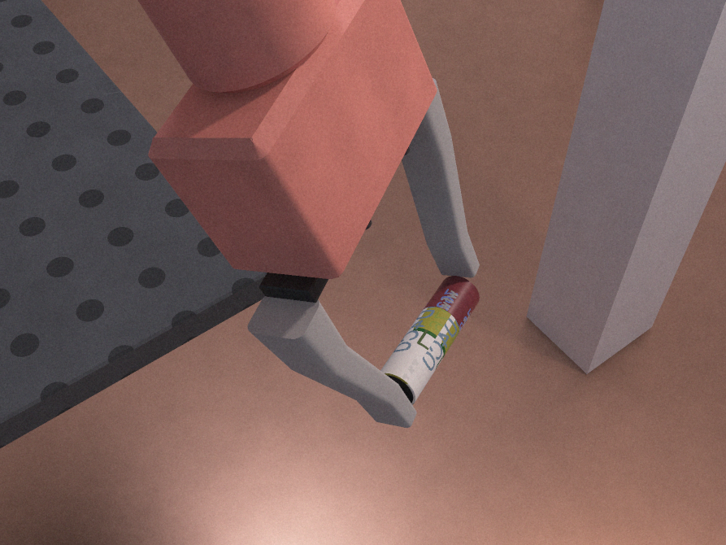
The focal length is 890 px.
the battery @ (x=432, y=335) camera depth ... 36cm
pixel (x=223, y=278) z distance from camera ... 68.8cm
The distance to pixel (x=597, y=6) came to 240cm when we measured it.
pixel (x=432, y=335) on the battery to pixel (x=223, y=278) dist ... 34.9cm
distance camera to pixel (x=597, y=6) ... 240cm
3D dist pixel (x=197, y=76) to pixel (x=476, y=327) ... 153.2cm
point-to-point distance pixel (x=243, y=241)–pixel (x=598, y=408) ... 146.6cm
